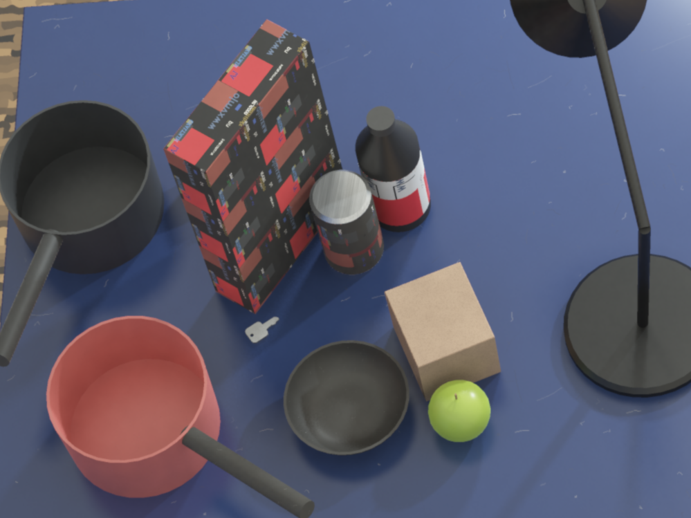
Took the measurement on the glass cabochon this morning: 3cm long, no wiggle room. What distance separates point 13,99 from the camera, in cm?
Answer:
401cm
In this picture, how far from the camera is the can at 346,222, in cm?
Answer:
295cm
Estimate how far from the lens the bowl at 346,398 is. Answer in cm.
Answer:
298cm
